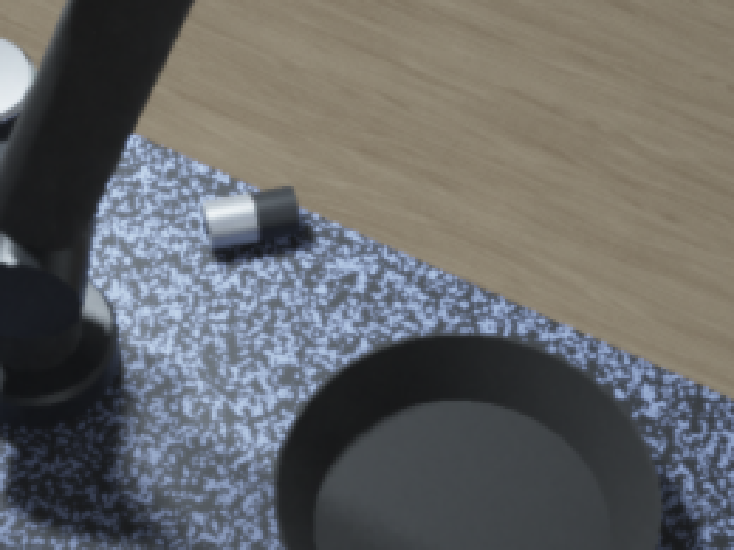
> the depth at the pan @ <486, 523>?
Approx. 1.98 m
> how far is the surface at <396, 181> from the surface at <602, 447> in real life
Approx. 0.93 m
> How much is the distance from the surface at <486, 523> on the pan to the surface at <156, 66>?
Approx. 0.41 m
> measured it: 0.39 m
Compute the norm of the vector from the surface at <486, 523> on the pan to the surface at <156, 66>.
0.39 m
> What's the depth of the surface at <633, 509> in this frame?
Approx. 1.85 m
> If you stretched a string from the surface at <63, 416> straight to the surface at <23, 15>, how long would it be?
Approx. 0.99 m
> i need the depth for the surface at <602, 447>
Approx. 1.88 m
